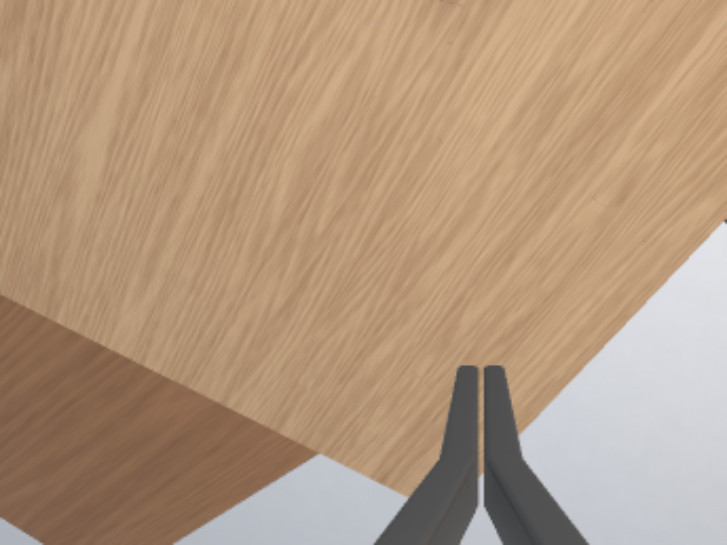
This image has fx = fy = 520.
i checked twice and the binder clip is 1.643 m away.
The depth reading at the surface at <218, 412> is 0.389 m.
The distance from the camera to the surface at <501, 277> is 0.291 m.
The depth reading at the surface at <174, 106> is 0.298 m.
